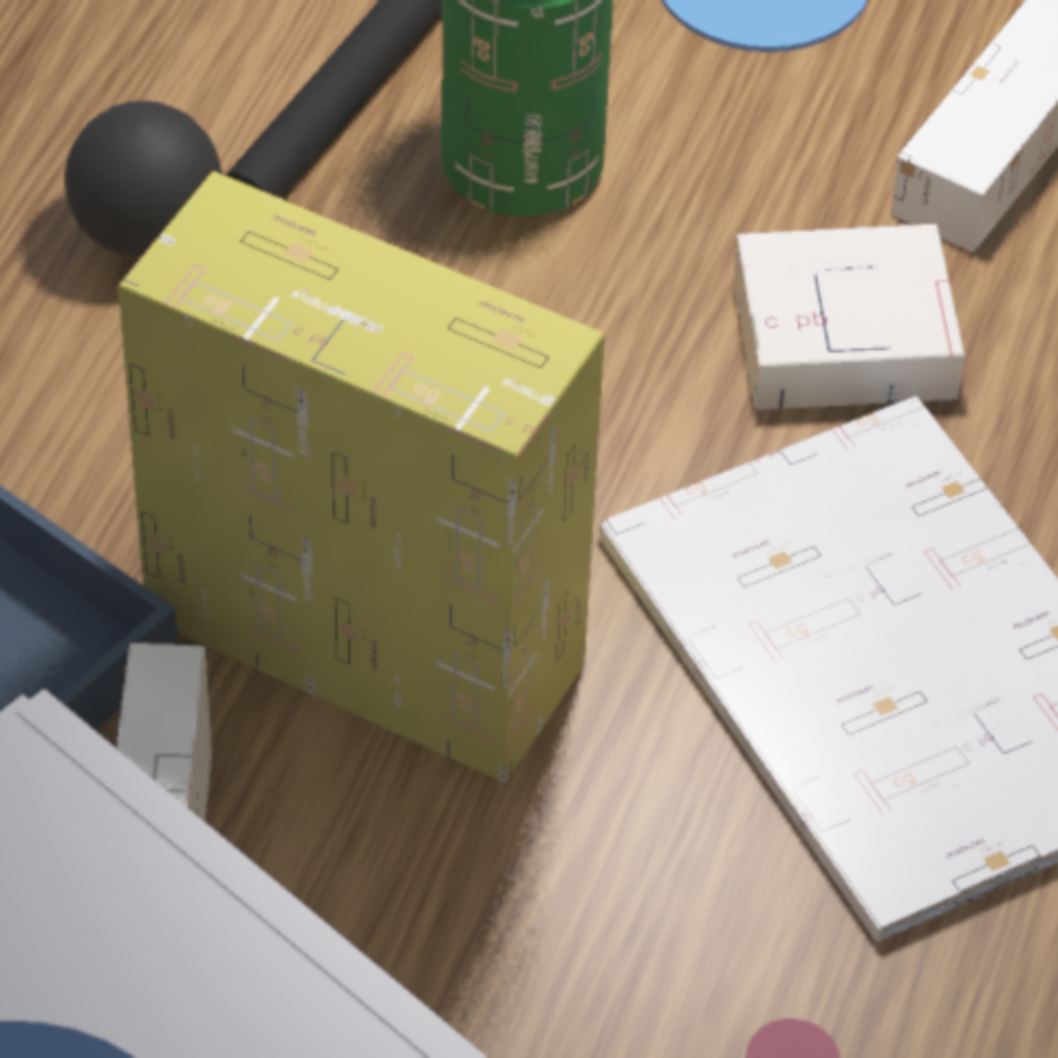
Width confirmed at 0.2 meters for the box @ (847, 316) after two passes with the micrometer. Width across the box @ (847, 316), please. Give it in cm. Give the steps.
Real span = 20.0 cm (from the question)
So the width is 20.0 cm.
